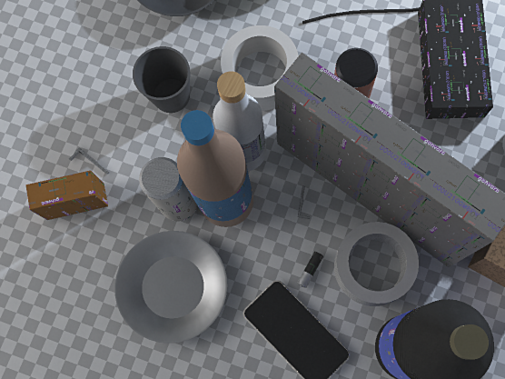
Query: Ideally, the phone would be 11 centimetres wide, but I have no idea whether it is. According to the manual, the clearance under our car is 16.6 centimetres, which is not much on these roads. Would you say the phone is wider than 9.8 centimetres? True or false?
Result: false
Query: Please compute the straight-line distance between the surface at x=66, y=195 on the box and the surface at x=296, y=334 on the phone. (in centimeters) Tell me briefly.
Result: roughly 35.2 centimetres
